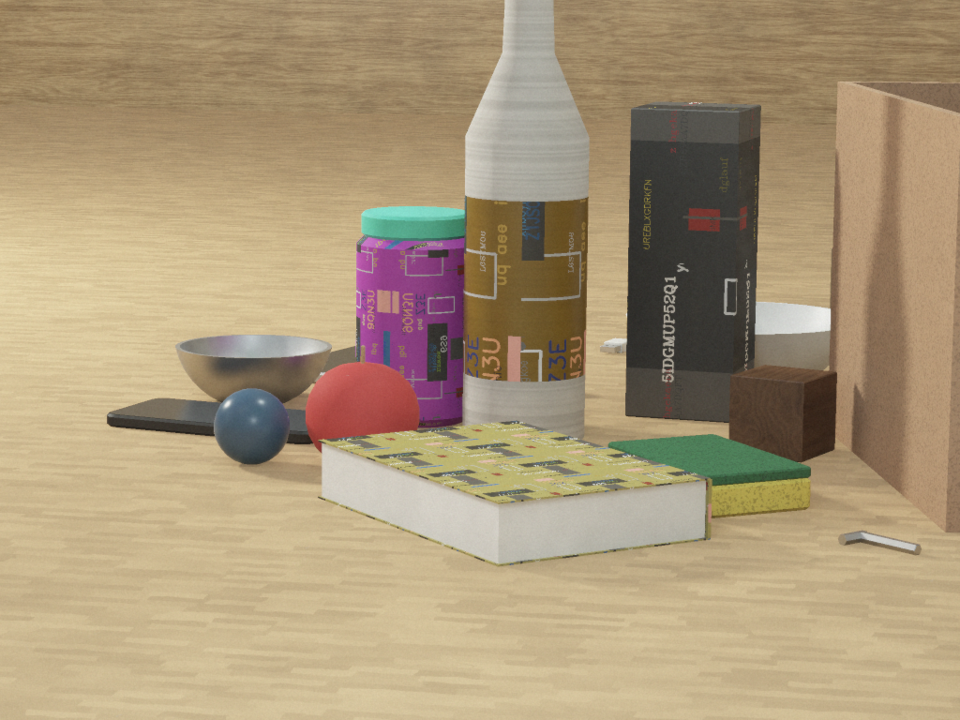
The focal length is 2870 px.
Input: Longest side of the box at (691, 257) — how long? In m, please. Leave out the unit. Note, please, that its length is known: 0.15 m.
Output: 0.15
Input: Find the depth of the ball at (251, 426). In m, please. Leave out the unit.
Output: 1.23
